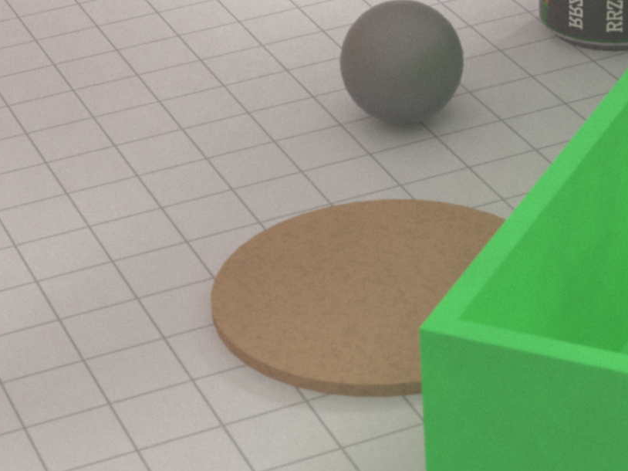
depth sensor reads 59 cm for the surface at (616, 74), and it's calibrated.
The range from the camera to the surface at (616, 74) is 59 cm.
